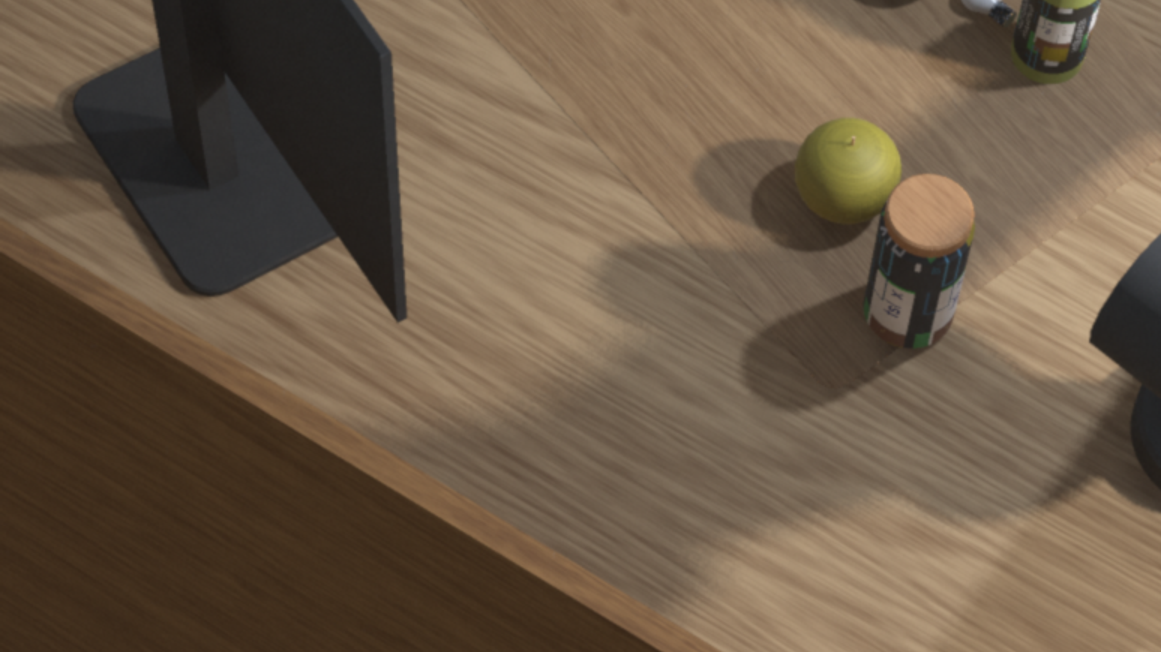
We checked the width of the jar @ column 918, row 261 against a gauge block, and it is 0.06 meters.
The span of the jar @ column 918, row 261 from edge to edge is 0.06 meters.
